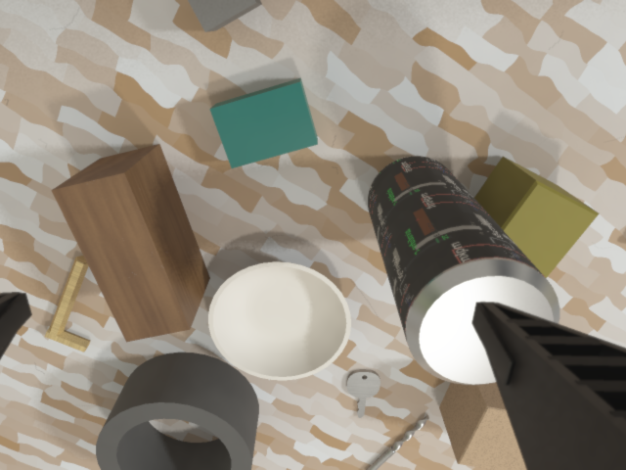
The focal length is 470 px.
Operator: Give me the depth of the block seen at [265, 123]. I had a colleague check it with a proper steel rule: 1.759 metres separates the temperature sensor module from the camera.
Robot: ~0.245 metres
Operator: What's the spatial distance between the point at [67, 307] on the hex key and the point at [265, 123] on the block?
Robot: ~0.184 metres
